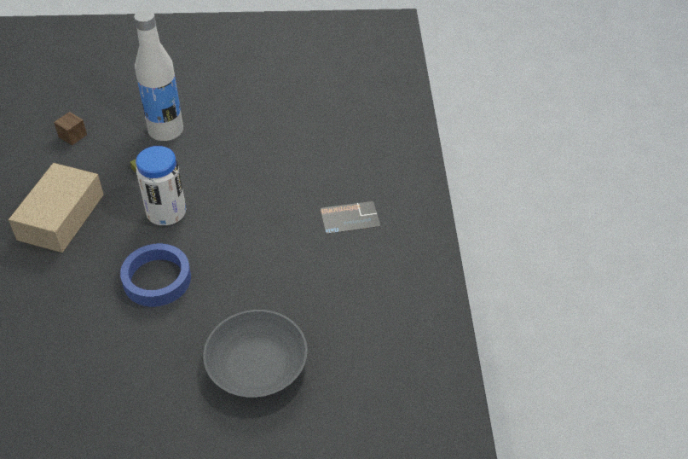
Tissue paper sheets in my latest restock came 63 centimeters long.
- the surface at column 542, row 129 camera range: 274.6 centimeters.
